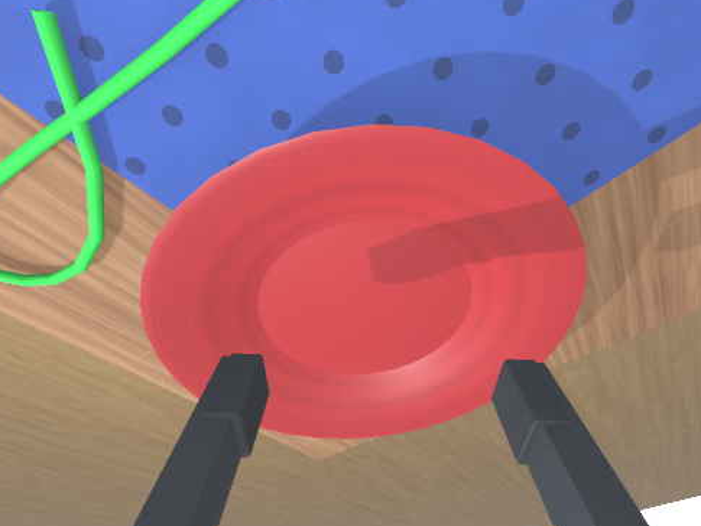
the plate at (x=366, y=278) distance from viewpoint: 0.124 m
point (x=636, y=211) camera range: 0.118 m
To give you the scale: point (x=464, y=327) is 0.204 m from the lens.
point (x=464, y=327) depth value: 0.204 m
